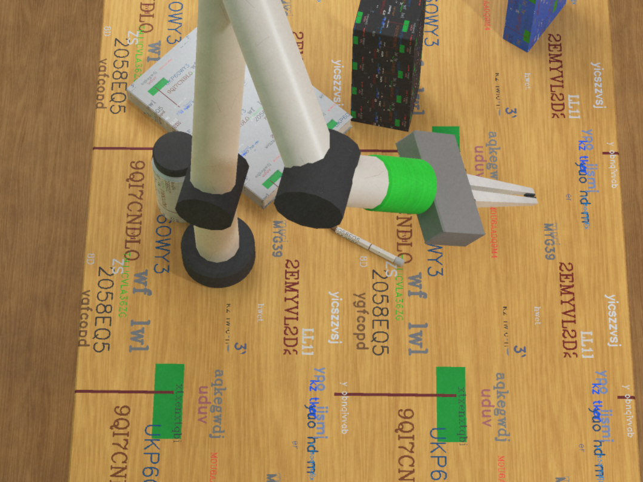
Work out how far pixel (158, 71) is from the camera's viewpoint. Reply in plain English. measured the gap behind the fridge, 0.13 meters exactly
The camera sees pixel (158, 71) at a depth of 2.55 meters.
